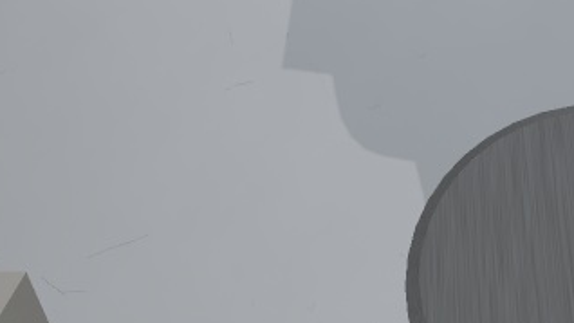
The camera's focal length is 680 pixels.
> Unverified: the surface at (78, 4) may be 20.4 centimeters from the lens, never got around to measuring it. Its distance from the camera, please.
39.9 centimeters
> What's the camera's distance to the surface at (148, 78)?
35.2 centimeters
